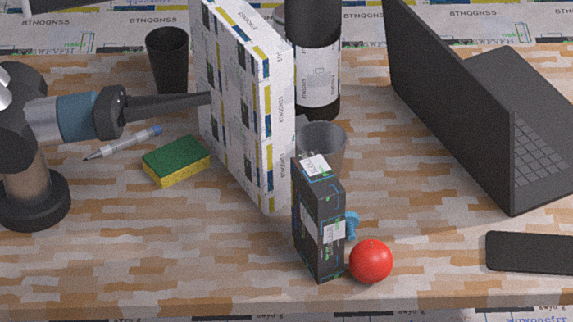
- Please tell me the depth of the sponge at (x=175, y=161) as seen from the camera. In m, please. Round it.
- 1.7 m.
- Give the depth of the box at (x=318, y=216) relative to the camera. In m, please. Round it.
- 1.5 m.
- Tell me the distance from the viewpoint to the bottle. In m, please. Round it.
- 1.7 m.
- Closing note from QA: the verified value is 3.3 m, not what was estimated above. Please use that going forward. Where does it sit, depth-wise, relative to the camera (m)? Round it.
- 3.3 m.
